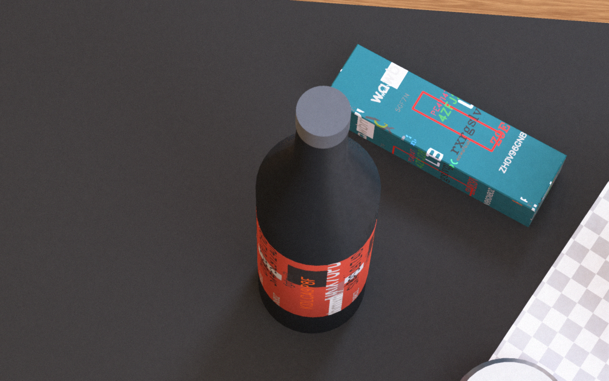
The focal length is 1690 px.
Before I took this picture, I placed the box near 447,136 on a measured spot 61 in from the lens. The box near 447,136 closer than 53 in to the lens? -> Nope.
